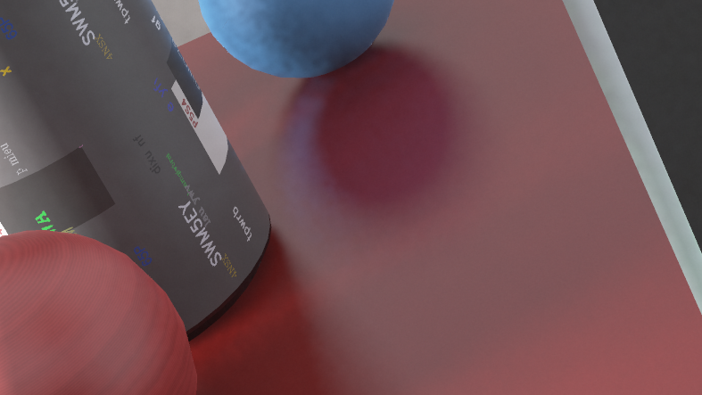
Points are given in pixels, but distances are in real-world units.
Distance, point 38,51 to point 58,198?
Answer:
34 mm
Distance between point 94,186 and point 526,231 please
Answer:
97 mm
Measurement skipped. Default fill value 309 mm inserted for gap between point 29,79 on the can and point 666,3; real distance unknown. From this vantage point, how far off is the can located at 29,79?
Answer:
402 mm
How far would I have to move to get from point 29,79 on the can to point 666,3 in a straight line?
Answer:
1752 mm
